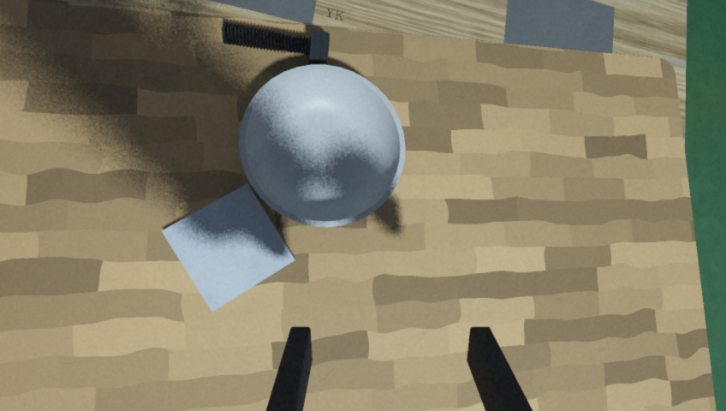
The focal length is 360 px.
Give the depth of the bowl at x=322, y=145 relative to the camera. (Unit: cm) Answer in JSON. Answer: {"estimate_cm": 21.3}
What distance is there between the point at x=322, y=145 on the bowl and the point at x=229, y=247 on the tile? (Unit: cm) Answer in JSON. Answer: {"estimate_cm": 7.7}
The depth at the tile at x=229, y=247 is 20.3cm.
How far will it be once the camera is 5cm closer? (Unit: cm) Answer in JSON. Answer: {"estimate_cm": 15.3}
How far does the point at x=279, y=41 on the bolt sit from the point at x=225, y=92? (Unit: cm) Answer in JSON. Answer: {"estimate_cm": 4.4}
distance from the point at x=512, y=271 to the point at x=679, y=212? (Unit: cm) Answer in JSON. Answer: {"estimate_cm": 14.9}
